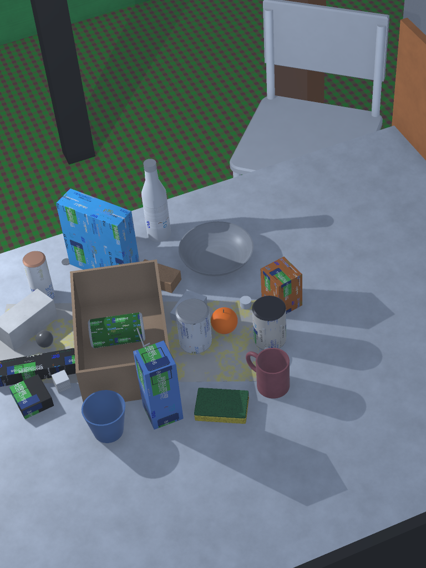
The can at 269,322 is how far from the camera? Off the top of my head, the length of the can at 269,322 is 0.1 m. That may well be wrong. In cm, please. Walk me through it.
True size ≈ 11.7 cm
Edge pixels: (268, 295), (270, 347)
Size in pixels = √((270 - 268)² + (347 - 295)²) = 52 px
Focal length ≈ 1040 px
Depth = focal length · true size / size in pixels = 1040 · 11.7 / 52 = 234.0 cm
